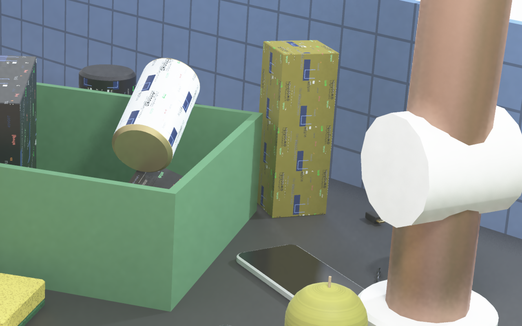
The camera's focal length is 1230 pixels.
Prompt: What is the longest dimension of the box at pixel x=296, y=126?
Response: about 0.21 m

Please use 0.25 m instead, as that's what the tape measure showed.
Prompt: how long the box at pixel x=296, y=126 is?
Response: 0.25 m

